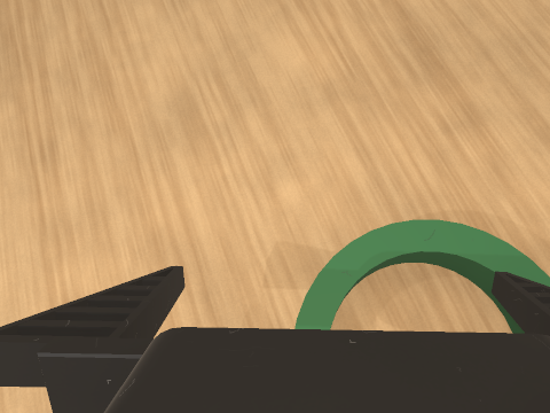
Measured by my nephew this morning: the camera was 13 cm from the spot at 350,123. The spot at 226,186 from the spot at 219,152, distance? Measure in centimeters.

I get 1.5 cm.

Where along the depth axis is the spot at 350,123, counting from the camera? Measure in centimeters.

It's 13 cm.

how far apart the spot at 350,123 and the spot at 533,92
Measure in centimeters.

It comes to 7.1 cm.

